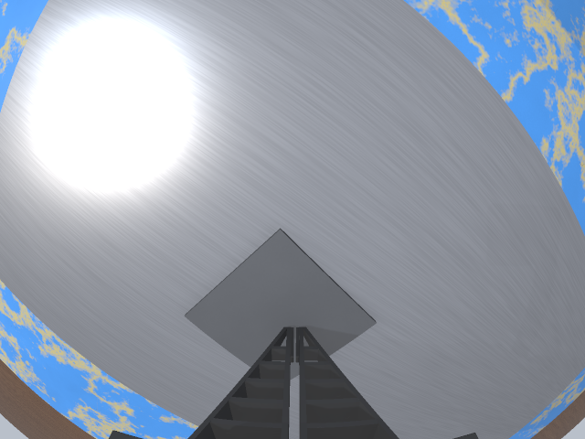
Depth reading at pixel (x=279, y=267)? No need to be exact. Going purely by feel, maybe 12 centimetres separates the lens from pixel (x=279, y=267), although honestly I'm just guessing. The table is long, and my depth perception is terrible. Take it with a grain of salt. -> 13 centimetres.
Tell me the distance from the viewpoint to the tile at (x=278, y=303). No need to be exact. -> The depth is 14 centimetres.
